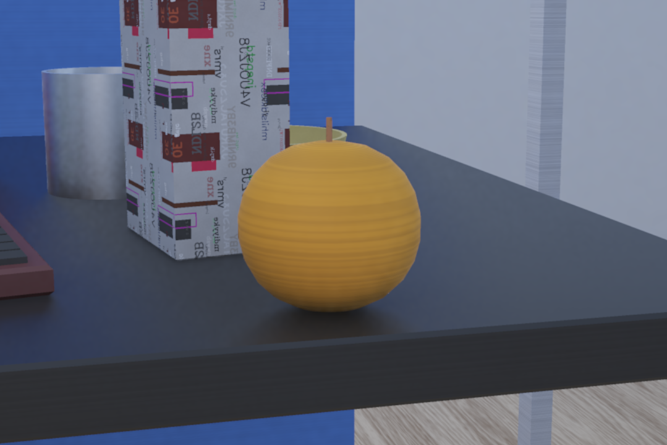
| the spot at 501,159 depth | 407.7 centimeters |
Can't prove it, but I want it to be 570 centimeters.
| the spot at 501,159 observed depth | 407.7 centimeters |
